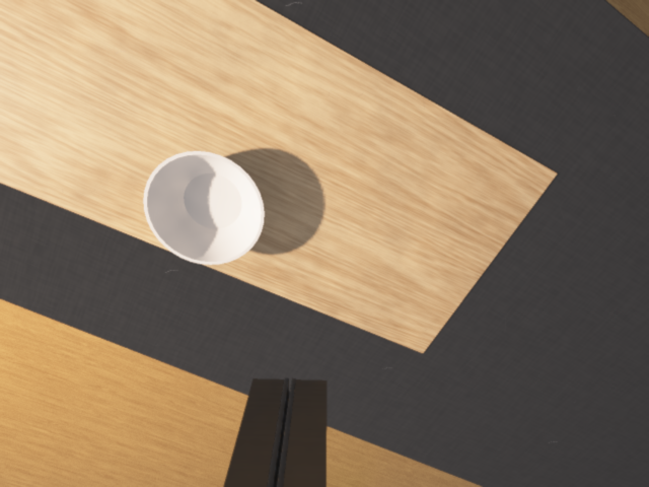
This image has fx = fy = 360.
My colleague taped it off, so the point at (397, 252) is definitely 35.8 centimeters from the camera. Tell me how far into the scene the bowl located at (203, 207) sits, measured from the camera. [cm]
33.1 centimeters
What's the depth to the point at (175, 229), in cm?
32.6 centimeters
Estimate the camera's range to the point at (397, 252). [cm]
35.8 centimeters
